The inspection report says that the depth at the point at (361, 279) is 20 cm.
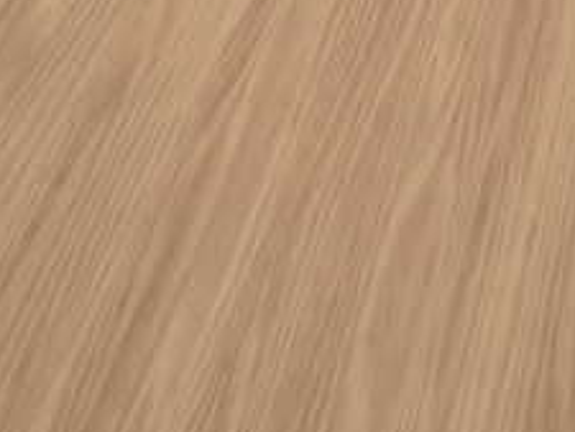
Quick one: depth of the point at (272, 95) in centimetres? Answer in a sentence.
The camera is 22.2 cm from the point at (272, 95).
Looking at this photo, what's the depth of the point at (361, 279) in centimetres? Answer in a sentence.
That's 20 cm.
